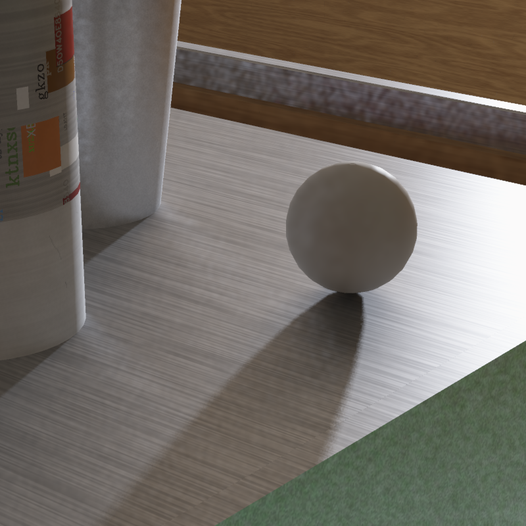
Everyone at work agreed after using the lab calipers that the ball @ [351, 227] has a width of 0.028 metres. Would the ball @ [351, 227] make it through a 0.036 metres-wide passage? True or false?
true
